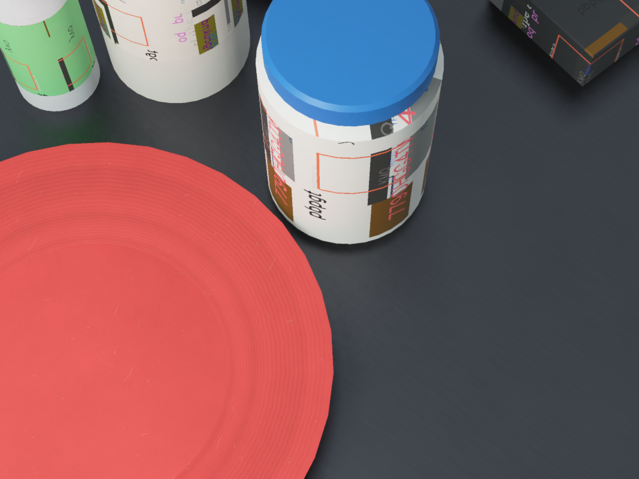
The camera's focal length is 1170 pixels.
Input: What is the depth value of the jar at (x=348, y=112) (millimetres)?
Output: 466 mm
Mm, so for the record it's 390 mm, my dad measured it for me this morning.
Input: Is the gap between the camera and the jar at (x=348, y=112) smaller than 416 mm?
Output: yes
